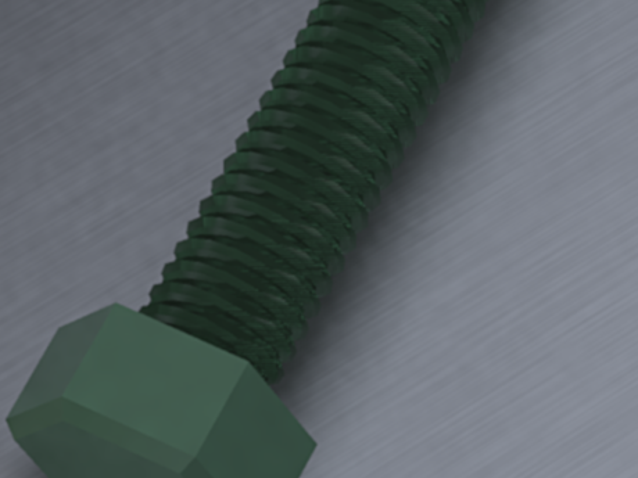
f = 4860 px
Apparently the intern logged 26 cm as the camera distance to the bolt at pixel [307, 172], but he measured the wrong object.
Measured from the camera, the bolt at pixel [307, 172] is 61 cm away.
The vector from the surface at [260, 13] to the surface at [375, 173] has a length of 4 cm.
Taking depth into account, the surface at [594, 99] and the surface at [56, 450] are 9 cm apart.
